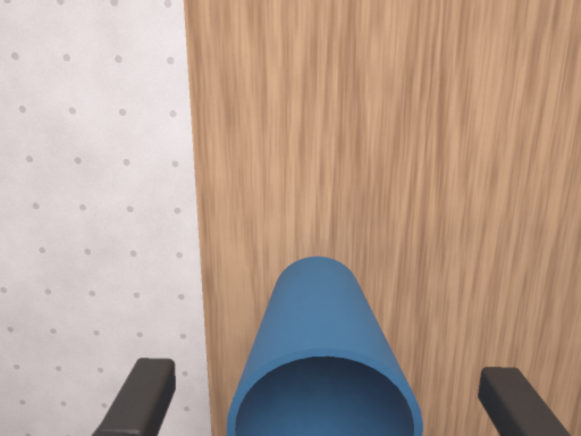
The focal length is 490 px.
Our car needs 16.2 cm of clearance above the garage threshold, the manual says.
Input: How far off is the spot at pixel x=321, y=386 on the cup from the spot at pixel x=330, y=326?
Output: 6.9 cm
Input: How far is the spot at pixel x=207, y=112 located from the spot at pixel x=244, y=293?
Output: 9.6 cm
